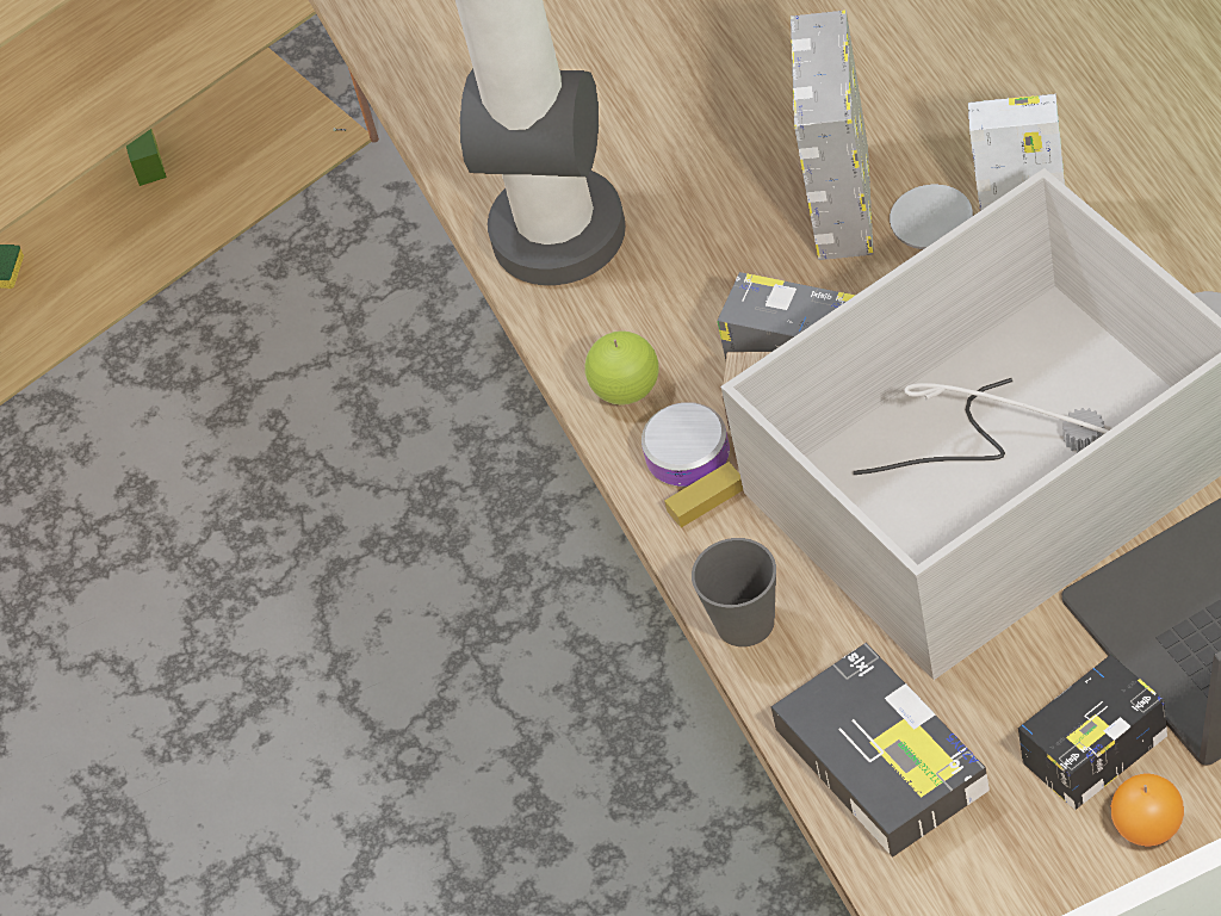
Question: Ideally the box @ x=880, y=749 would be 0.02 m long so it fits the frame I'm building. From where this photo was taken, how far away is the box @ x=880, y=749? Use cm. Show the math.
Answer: Real size ≈ 19.0 cm
Edges: (814, 676), (945, 819)
Size in pixels = sqrt((945 - 814)^2 + (819 - 676)^2) = 194 px
Focal length ≈ 3930 px
Distance = focal length * real size / size in pixels = 3930 * 19.0 / 194 = 384.9 cm
